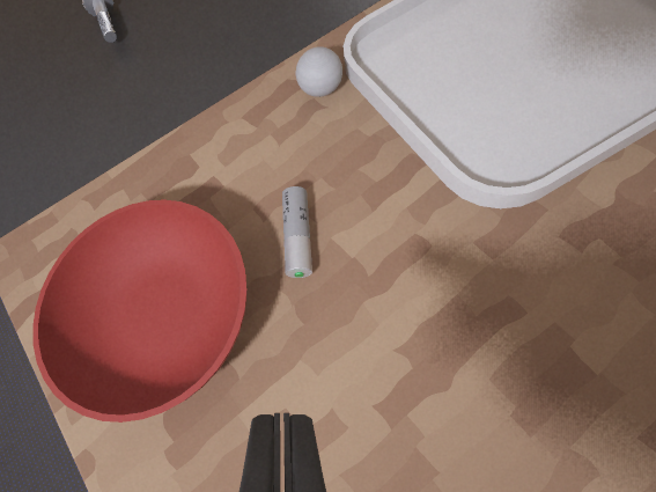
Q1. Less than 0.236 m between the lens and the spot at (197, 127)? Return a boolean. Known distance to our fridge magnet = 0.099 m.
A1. false

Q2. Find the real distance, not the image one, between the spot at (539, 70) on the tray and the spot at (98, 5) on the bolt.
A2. 0.325 m

